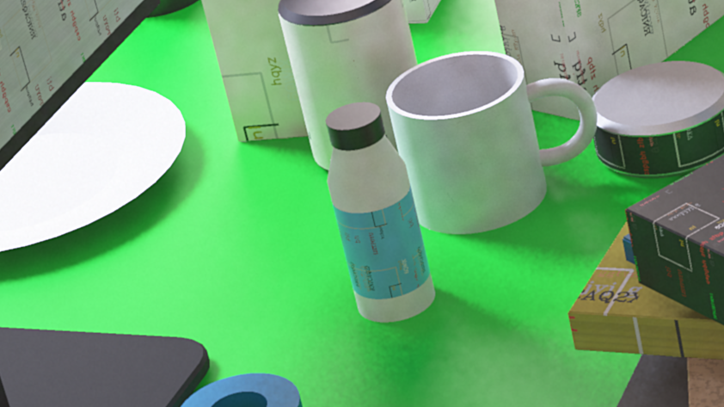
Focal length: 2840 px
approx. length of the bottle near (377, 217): 12 cm.
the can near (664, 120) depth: 162 cm.
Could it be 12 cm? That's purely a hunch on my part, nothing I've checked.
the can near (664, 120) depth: 162 cm.
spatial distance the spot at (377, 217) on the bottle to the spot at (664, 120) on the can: 20 cm.
